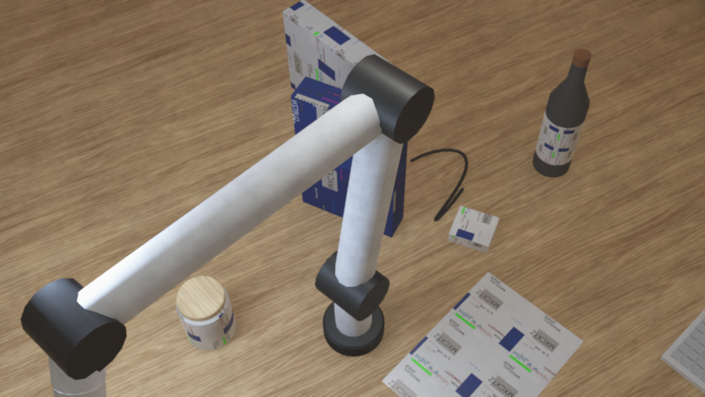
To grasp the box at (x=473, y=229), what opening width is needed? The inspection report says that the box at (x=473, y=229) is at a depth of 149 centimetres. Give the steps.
Distance = 149.0 cm, as given
Edges: (453, 222), (493, 235)
Span in pixels = √((493 - 453)² + (235 - 222)²) = 42 px
Focal length ≈ 780 px
Physical span = distance · span in pixels / focal length = 149.0 · 42 / 780 = 8.0 cm
